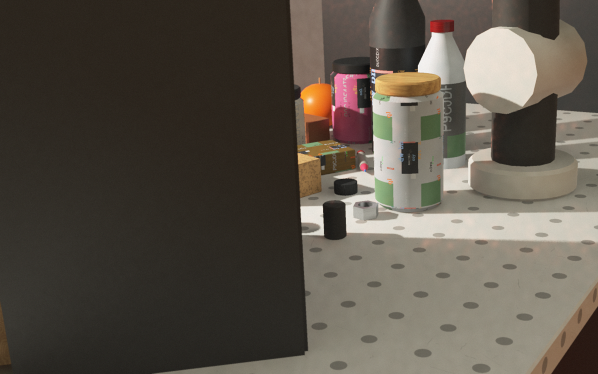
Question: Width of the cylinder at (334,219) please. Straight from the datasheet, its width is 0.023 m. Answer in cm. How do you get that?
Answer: Real span = 2.3 cm, as given
There's nothing to calculate: the width is 2.3 cm.
